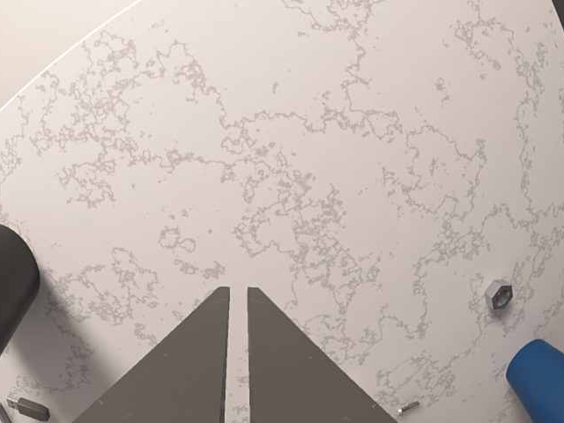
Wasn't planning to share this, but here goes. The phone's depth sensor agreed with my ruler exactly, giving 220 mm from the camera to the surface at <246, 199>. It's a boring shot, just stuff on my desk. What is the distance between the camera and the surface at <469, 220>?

242 mm.

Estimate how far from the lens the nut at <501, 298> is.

260 mm.

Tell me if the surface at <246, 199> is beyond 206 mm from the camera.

yes

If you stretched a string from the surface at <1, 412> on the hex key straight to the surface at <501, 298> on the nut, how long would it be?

I get 480 mm.

